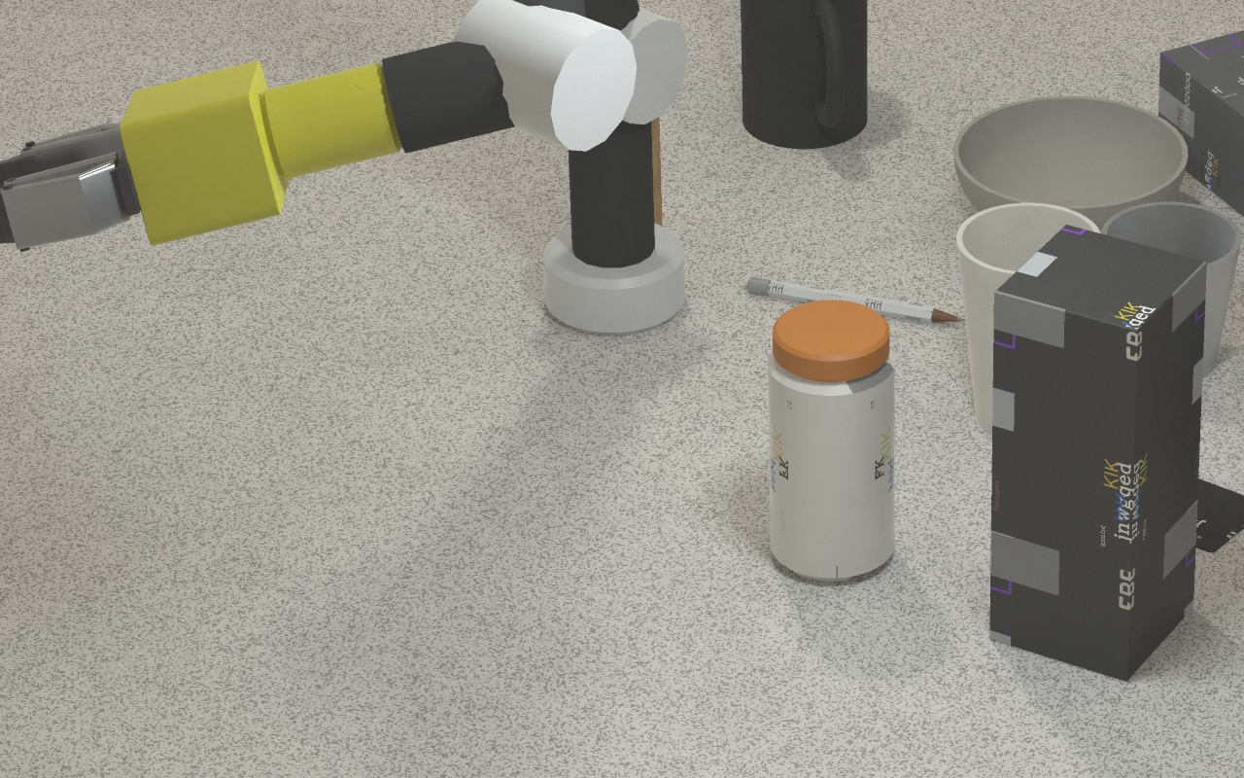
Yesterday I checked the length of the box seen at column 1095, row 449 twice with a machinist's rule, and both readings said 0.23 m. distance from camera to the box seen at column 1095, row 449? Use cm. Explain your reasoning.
True size ~ 23.0 cm (from the question)
Opposite edges: (1085, 668), (1102, 234)
Size in pixels = sqrt((1102 - 1085)**2 + (668 - 234)**2) = 434 px
Focal length ~ 4890 px
Depth = focal length * true size / size in pixels = 4890 * 23.0 / 434 = 259.1 cm
